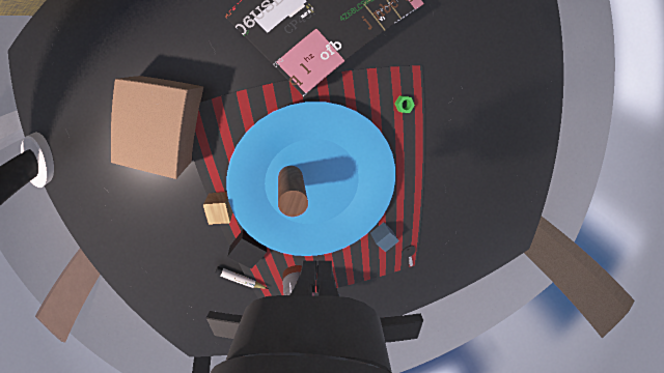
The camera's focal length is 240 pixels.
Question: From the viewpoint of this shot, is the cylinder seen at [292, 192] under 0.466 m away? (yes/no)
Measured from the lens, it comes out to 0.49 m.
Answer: No

